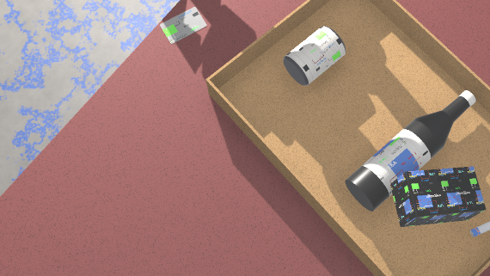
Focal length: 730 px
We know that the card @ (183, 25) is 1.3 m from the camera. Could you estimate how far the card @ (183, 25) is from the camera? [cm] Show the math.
Distance = 130.0 cm (given)
No estimate is needed, so the answer is 130.0 cm.
